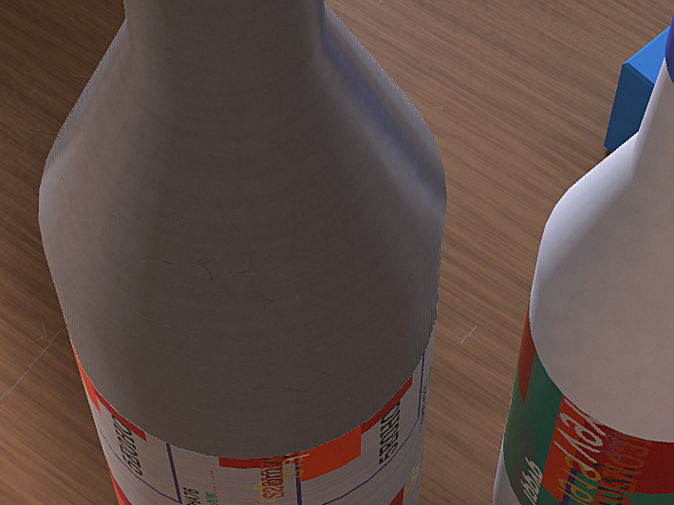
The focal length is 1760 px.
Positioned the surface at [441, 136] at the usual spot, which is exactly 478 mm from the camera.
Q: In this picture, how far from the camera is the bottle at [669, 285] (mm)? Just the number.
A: 294
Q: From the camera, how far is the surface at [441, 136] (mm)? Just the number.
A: 478
